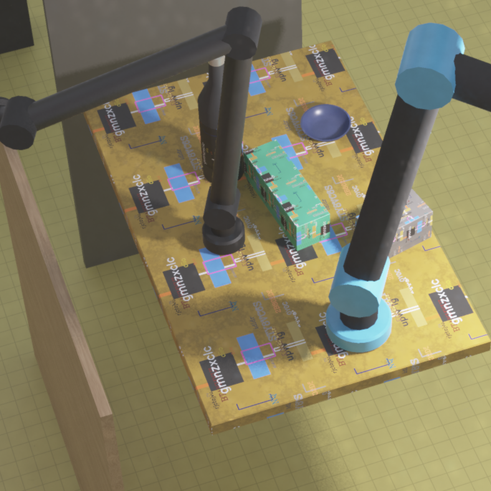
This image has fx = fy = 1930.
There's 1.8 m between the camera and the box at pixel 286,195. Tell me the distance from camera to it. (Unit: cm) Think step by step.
Depth ≈ 180.0 cm, as given
So the depth is 180.0 cm.
